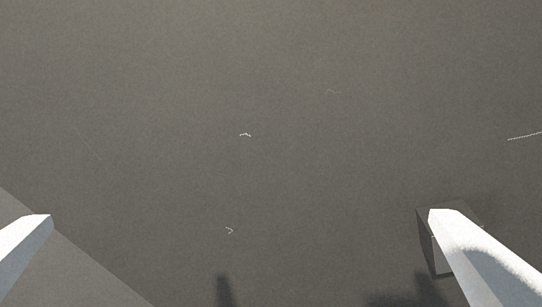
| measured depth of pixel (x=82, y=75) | 20.7 centimetres |
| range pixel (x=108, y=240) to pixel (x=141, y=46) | 13.1 centimetres |
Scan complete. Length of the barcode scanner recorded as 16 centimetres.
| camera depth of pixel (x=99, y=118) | 21.7 centimetres |
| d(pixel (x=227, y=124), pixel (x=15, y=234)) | 13.5 centimetres |
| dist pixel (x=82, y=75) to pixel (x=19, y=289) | 17.1 centimetres |
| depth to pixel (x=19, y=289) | 27.4 centimetres |
